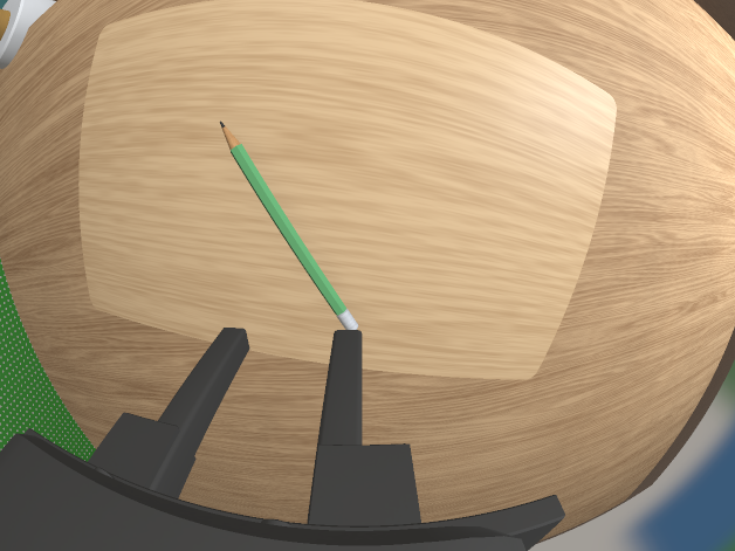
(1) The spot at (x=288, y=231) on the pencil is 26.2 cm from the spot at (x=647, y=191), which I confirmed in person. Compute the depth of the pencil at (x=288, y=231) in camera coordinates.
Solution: about 15.4 cm
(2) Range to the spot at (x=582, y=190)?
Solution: about 15.6 cm
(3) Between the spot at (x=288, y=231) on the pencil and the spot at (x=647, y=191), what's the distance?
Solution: 26.2 cm
